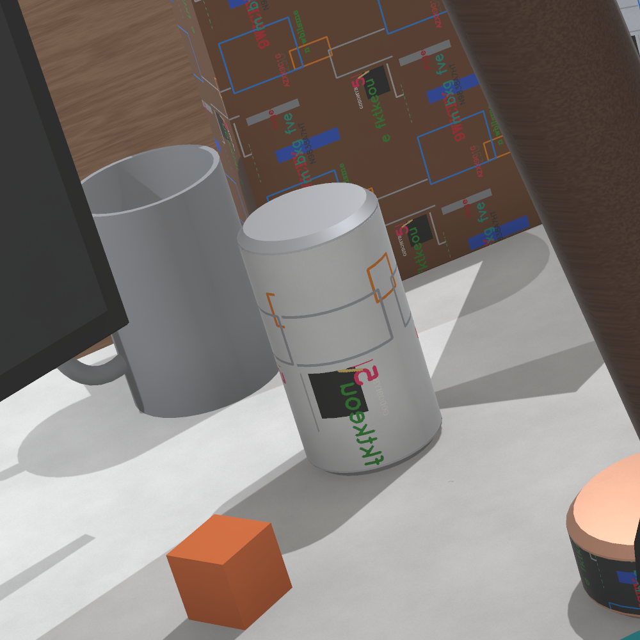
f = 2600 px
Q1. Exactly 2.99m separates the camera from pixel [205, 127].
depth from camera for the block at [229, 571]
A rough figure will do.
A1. 0.99m

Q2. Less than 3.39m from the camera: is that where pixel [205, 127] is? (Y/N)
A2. Y

